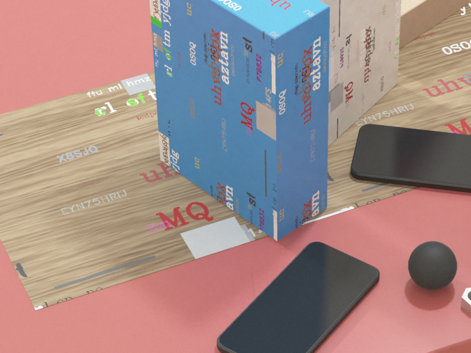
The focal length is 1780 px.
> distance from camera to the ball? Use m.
1.42
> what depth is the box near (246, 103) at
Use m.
1.42
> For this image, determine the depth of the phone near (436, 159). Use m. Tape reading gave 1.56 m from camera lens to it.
1.56
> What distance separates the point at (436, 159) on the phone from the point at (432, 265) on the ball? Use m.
0.16
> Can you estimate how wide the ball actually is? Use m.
0.04
